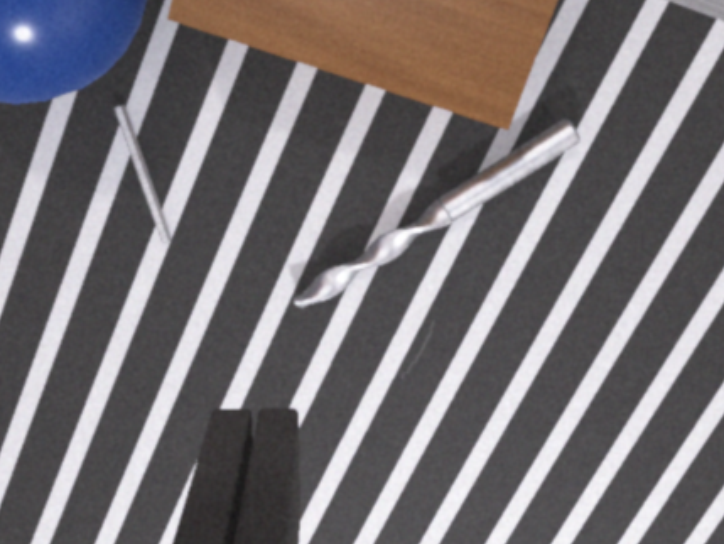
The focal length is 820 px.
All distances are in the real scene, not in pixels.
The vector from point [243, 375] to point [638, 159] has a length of 138 mm.
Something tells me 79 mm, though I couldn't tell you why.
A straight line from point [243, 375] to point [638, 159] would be 138 mm long.
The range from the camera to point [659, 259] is 252 mm.
